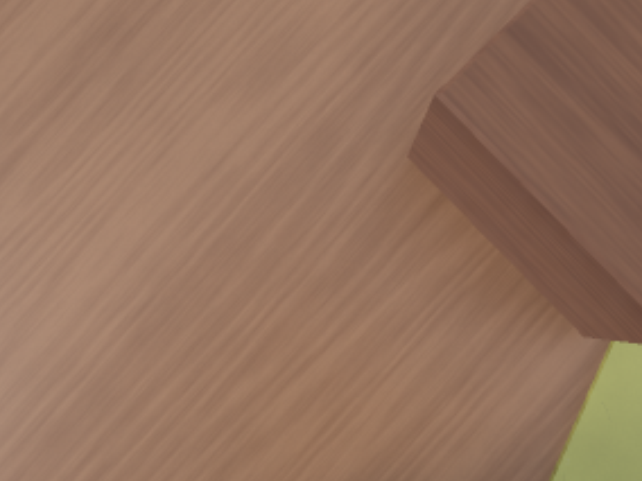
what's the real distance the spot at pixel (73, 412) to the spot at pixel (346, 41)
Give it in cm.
Close to 10 centimeters.

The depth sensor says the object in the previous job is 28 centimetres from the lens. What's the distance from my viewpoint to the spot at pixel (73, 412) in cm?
Depth: 17.3 centimeters.

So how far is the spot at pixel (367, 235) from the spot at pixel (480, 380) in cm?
They're about 4 centimeters apart.

